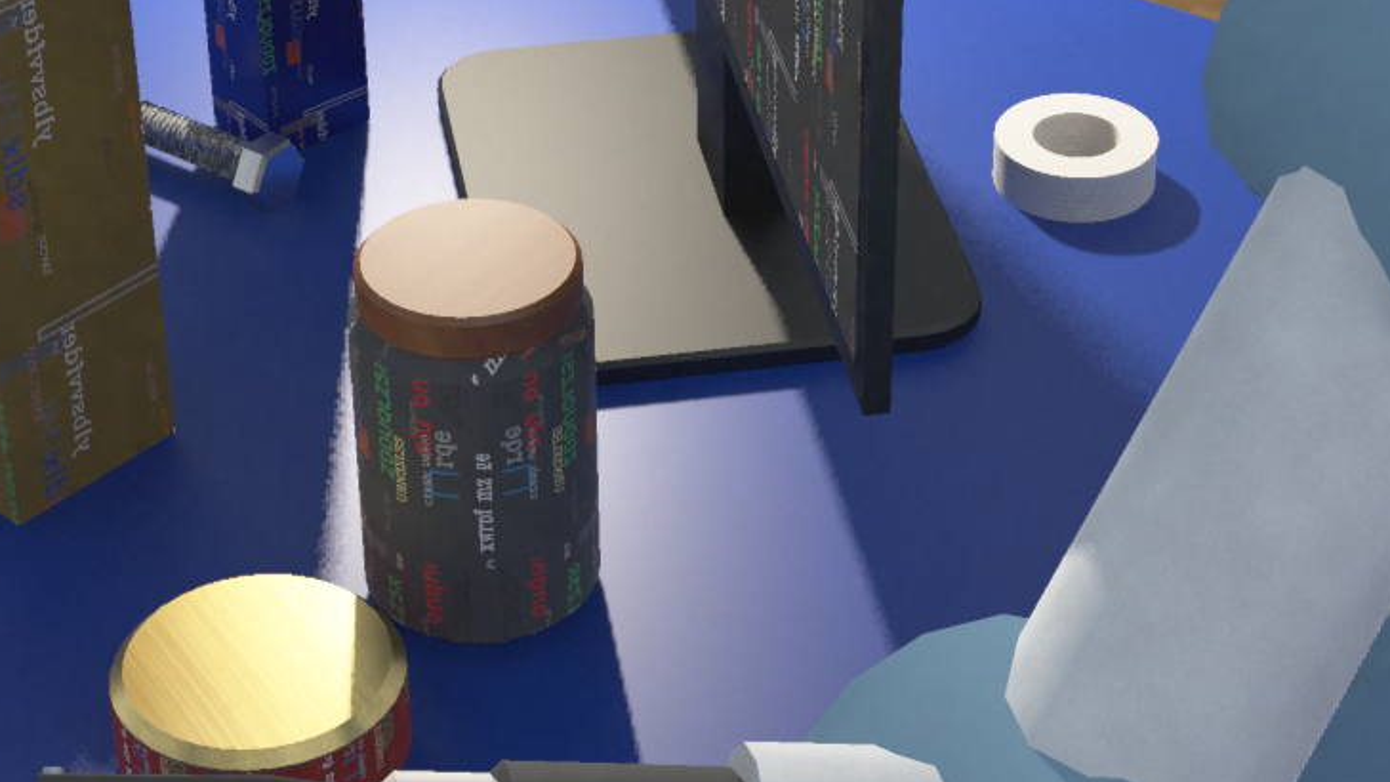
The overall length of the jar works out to 0.13 m.
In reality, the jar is 0.07 m wide.
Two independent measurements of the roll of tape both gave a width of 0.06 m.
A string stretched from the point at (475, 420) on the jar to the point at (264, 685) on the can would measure 0.1 m.
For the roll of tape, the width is 0.06 m.
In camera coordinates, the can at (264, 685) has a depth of 0.99 m.
